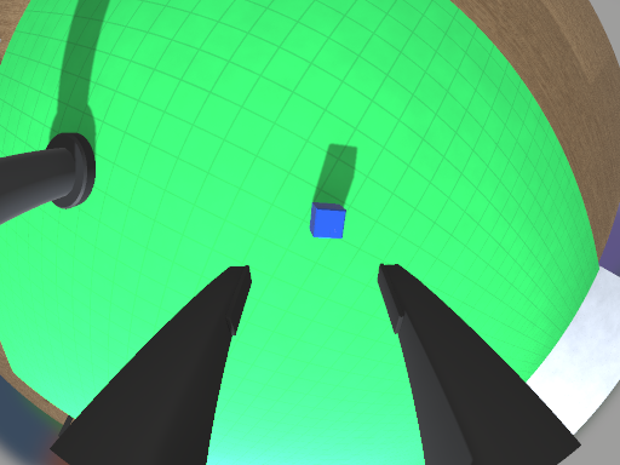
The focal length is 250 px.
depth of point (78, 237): 22.5 centimeters.
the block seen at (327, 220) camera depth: 23.6 centimeters.
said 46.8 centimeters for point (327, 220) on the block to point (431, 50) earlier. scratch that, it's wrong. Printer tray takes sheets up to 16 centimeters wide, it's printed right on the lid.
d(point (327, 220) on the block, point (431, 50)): 23.9 centimeters.
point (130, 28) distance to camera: 16.1 centimeters.
